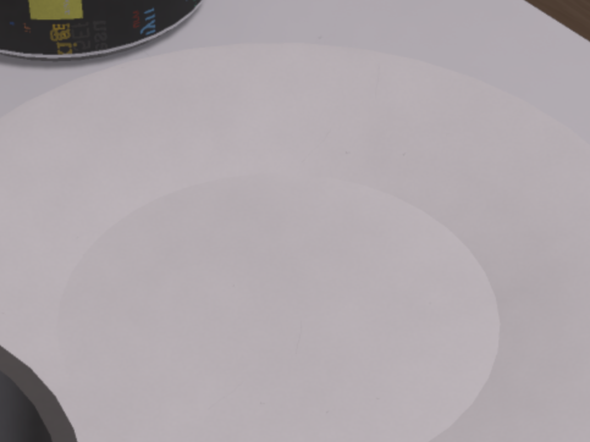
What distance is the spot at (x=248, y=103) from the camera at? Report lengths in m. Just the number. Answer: 0.416
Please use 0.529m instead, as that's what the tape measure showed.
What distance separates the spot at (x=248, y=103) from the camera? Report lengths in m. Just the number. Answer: 0.529
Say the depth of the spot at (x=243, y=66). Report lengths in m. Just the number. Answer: 0.537
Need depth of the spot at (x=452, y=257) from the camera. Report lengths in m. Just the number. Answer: 0.489
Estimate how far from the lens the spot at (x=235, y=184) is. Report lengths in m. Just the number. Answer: 0.513
